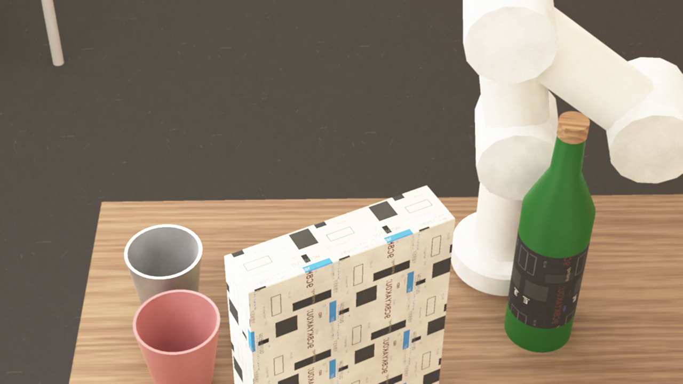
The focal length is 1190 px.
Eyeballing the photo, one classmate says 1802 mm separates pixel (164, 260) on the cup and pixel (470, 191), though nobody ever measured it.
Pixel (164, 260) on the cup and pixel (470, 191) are 1479 mm apart.
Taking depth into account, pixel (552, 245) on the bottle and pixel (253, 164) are 1655 mm apart.
